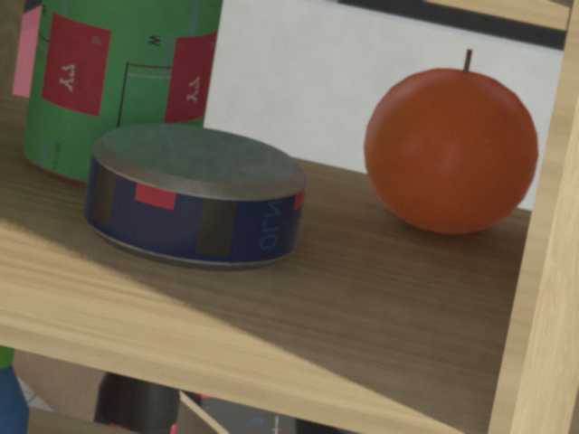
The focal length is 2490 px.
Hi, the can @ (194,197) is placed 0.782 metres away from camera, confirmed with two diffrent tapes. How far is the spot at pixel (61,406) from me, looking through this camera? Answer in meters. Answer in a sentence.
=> The spot at pixel (61,406) has a depth from the camera of 1.325 metres.
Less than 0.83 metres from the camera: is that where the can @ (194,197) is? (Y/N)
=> Y
